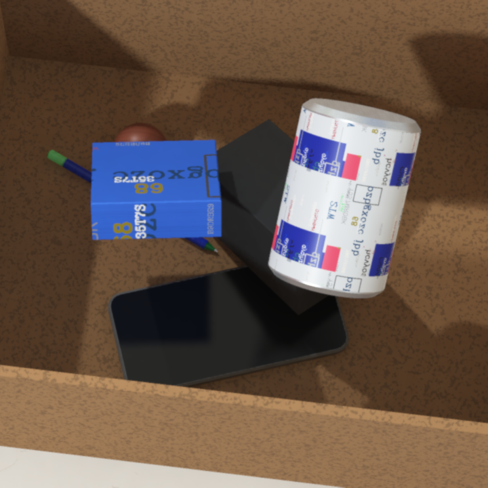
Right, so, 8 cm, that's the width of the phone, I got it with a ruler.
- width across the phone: 8 cm
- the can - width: 7.6 cm
